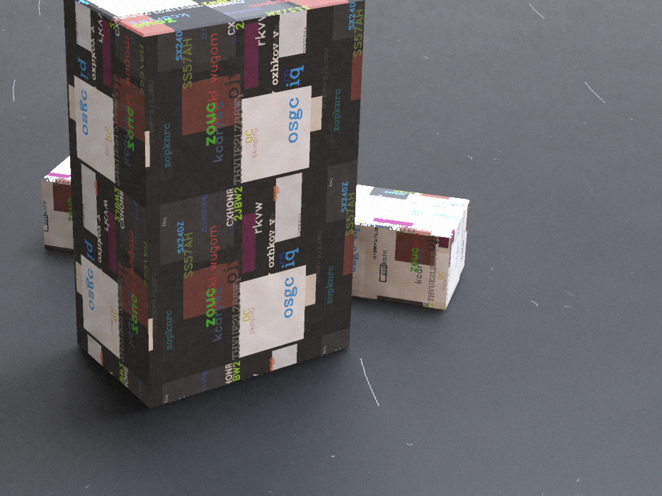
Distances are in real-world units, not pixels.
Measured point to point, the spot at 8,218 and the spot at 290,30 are 0.26 metres apart.
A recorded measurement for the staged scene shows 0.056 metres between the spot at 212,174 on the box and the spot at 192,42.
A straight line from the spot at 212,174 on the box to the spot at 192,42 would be 0.056 metres long.
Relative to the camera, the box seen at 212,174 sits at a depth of 0.607 metres.
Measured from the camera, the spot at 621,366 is 0.68 metres away.
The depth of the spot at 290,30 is 0.604 metres.
